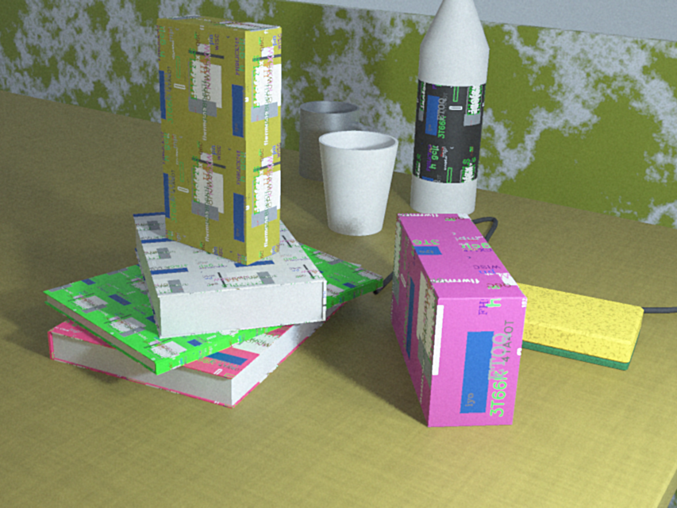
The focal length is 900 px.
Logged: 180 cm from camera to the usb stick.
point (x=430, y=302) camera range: 60.1 cm.
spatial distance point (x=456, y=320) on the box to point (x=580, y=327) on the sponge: 17 cm.
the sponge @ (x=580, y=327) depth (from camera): 70.8 cm.
